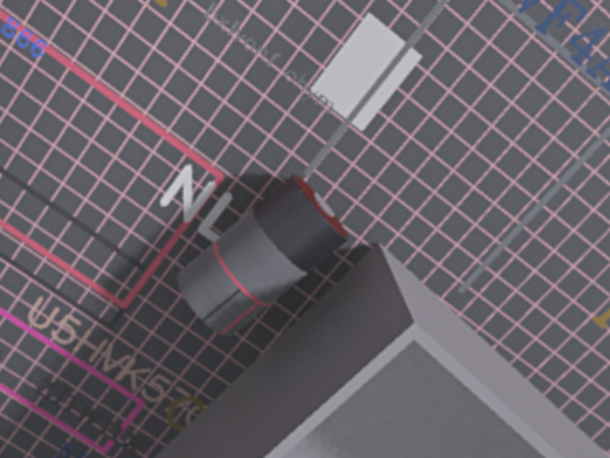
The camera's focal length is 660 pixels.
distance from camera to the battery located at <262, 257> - 241 mm
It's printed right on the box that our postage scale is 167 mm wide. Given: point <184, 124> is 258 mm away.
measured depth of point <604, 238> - 278 mm
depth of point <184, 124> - 258 mm
